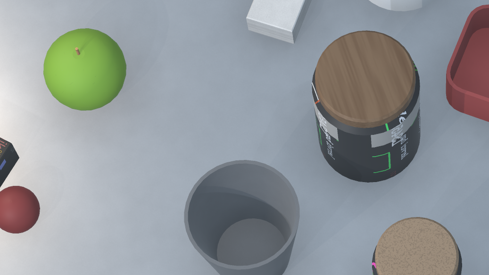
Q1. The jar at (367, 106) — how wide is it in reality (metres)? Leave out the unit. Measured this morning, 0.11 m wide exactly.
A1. 0.11

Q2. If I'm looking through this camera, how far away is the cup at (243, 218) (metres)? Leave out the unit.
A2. 2.09

